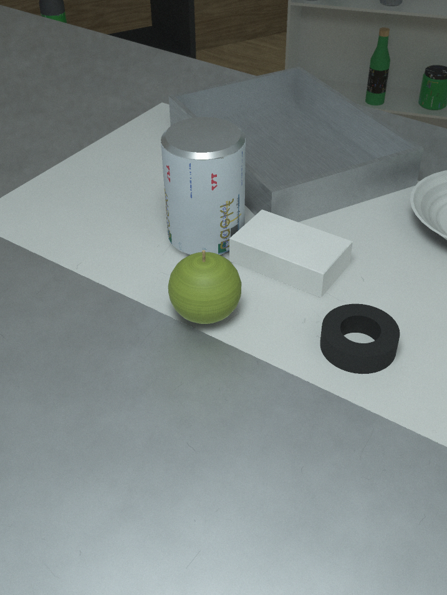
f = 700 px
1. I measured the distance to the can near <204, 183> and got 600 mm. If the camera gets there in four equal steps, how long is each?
150 mm
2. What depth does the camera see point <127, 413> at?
515 mm
